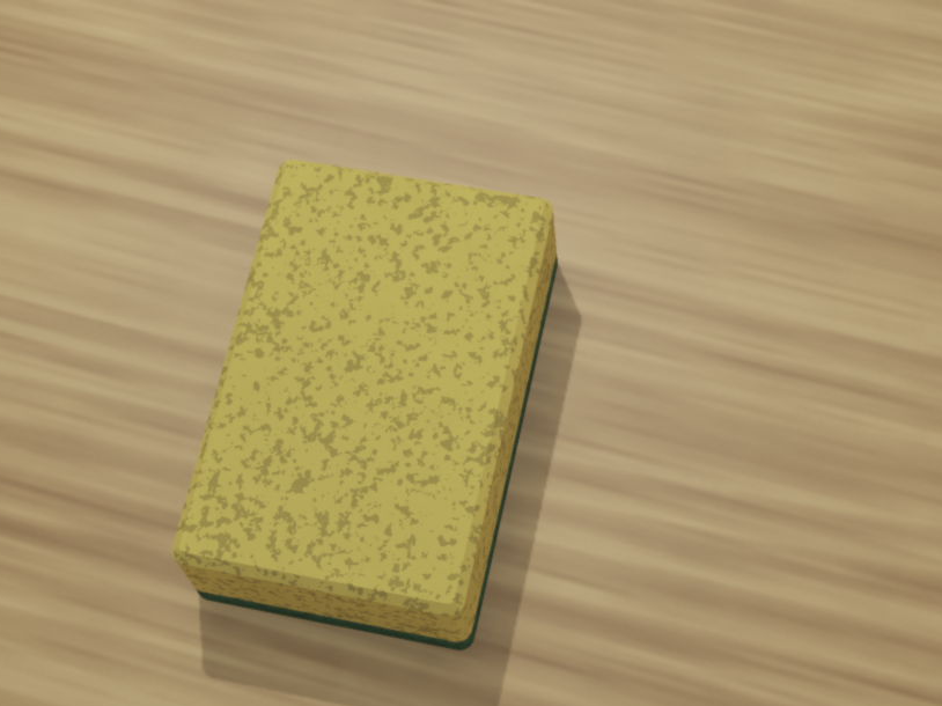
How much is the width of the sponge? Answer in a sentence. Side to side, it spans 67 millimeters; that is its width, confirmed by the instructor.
The sponge has a width of 67 millimeters.
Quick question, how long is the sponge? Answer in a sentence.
Along its longest axis, the sponge measures 102 millimeters.
